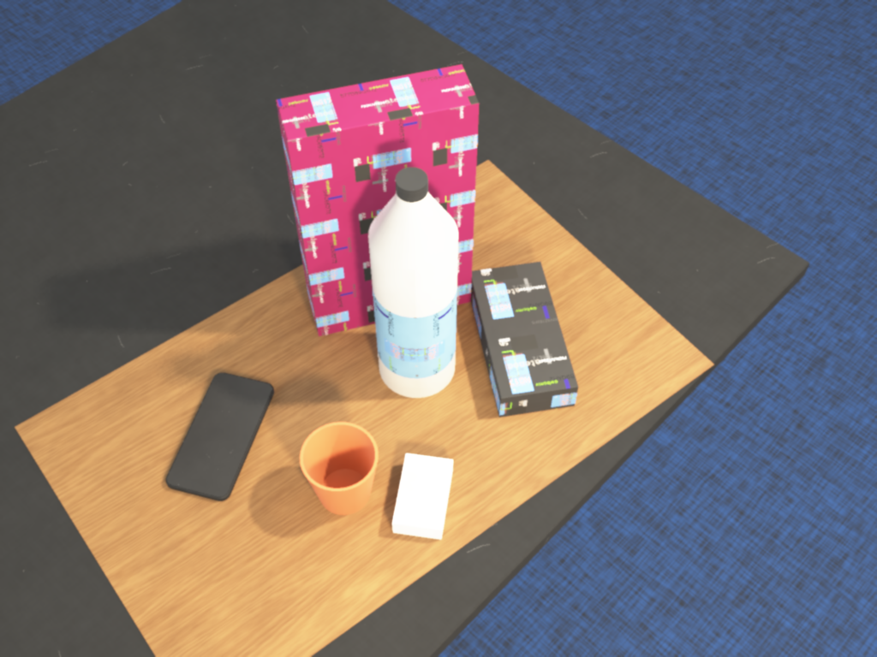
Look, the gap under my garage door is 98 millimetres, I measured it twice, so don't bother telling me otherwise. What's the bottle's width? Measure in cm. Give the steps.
Depth ≈ 105.5 cm
Endpoints: (372, 282), (456, 282)
Size in pixels = 456 − 372 = 84 px
Focal length ≈ 1050 px
Physical size = depth × size in pixels ÷ focal length = 105.5 × 84 ÷ 1050 = 8.4 cm
